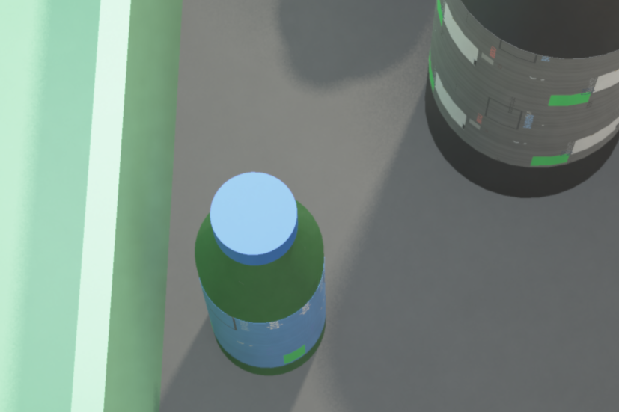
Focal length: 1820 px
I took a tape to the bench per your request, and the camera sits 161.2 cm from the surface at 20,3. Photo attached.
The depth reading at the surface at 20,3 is 161.2 cm.
